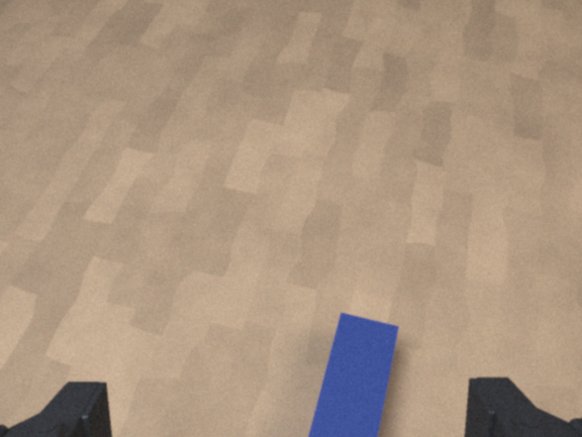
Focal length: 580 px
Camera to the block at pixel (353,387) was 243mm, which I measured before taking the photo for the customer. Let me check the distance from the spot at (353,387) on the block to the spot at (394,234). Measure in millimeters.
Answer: about 101mm
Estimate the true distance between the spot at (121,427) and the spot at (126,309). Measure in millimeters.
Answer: about 59mm
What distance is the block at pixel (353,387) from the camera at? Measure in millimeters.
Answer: 243mm
